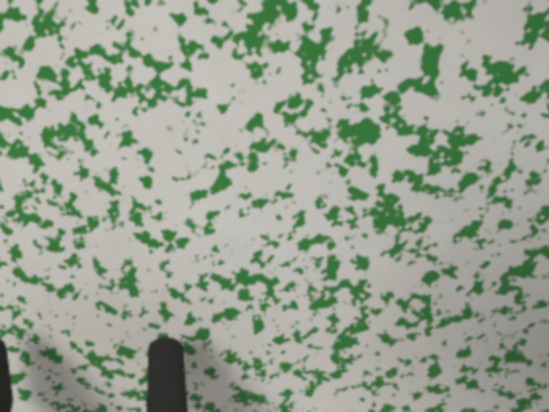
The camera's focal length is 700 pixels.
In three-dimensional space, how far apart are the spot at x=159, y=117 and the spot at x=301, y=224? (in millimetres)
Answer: 31mm or so.
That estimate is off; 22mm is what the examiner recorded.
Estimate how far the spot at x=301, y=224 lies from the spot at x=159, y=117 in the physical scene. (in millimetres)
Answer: The stated value is 22mm.
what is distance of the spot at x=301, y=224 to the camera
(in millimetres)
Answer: It's 87mm away.
